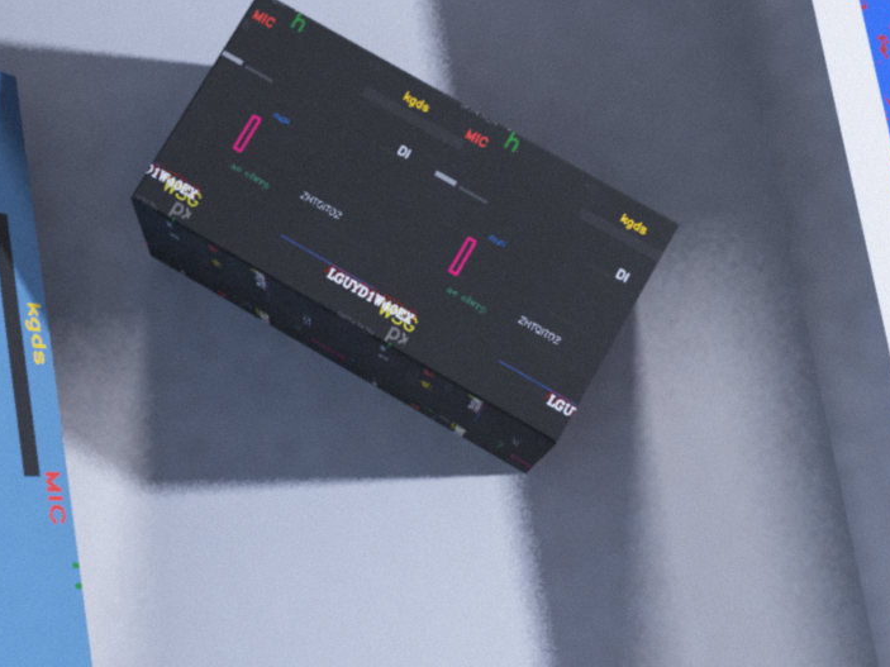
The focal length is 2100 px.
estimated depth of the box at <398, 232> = 52.6 cm
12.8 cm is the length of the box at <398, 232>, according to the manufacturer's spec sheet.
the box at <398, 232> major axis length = 12.8 cm
